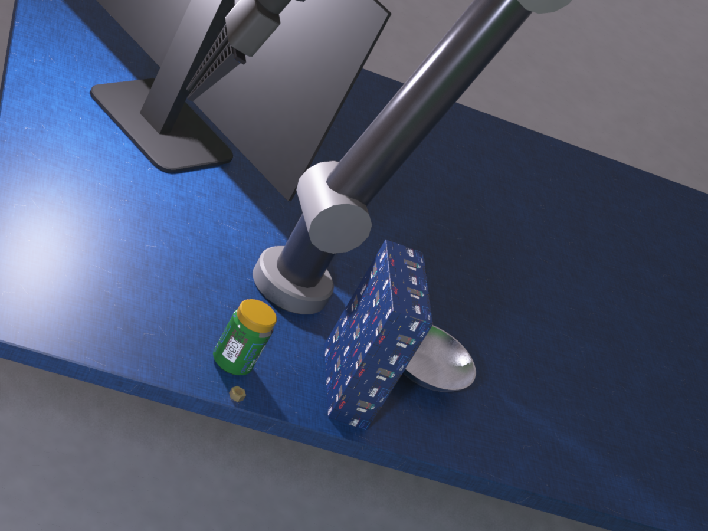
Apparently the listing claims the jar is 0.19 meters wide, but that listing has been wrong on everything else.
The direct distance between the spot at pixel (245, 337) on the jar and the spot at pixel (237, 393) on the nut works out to 0.08 meters.
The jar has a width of 0.06 meters.
